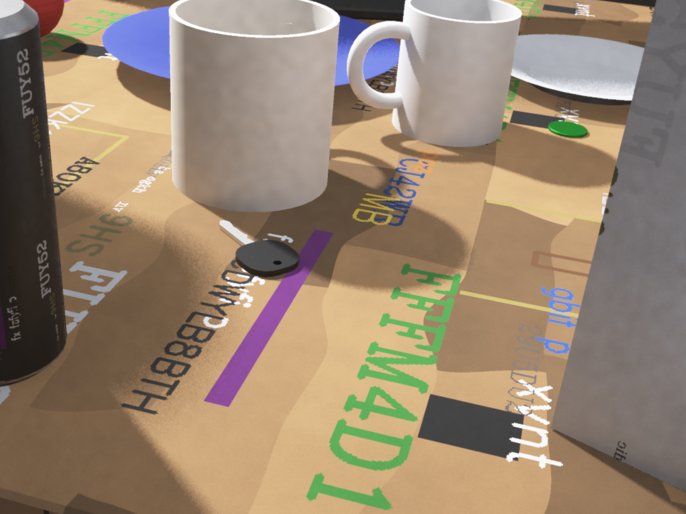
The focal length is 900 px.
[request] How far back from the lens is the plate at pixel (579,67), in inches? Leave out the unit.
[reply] 28.3
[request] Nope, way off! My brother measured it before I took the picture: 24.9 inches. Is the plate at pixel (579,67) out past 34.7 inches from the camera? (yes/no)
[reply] No
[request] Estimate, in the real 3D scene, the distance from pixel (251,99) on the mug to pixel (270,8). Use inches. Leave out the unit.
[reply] 3
